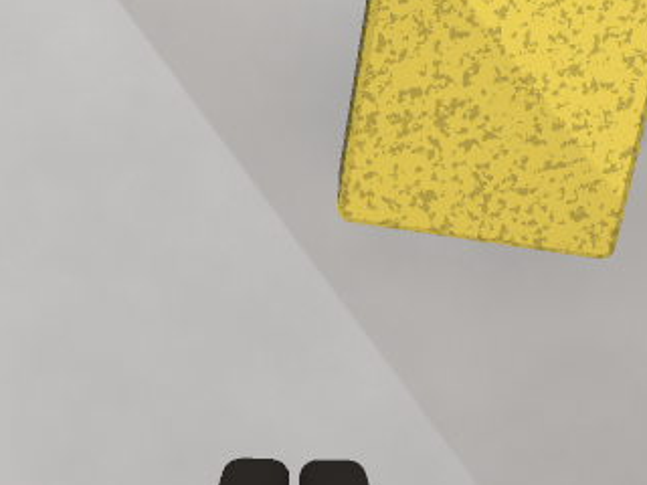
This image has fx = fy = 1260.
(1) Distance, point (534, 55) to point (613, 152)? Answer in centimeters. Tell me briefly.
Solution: It comes to 3.3 cm.
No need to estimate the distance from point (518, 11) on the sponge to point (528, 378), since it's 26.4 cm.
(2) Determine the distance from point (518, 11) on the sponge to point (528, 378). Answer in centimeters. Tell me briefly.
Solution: It comes to 26.4 cm.
